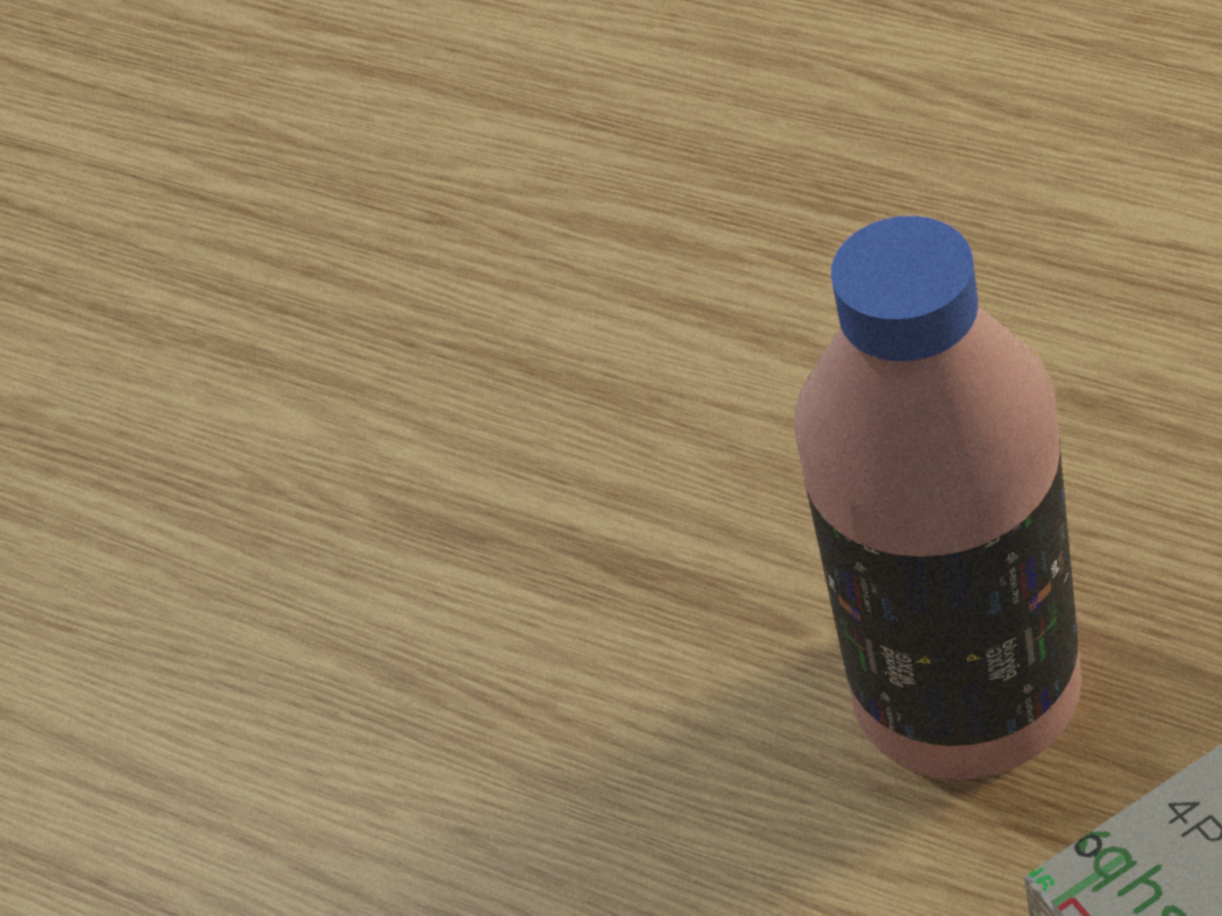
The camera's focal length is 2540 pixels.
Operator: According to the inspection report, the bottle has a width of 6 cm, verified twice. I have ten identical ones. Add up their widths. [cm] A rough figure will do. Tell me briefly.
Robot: It works out to 60 cm.
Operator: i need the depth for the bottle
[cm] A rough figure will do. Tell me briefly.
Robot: Depth: 58 cm.
